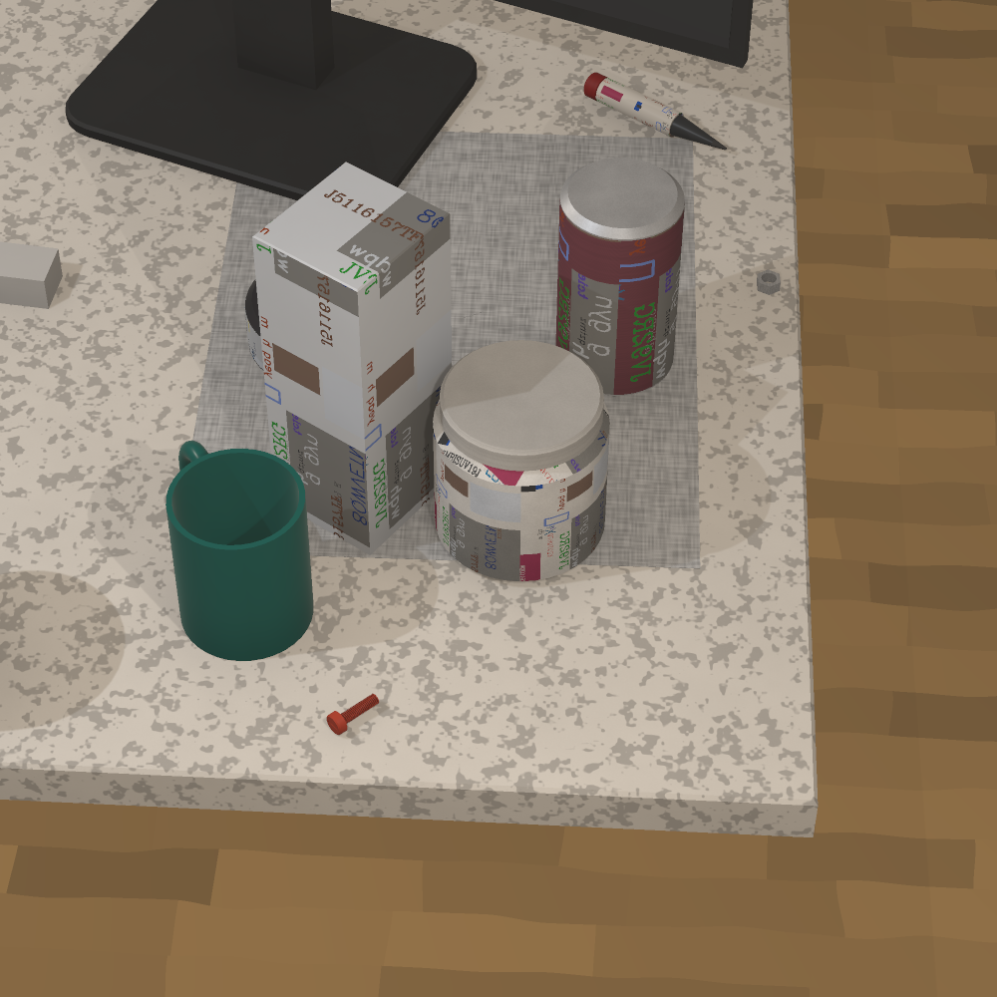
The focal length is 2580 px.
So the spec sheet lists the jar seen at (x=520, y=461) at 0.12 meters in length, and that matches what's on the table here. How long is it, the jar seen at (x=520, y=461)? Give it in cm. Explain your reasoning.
Actual size ≈ 12.0 cm (from the question)
So the length is 12.0 cm.
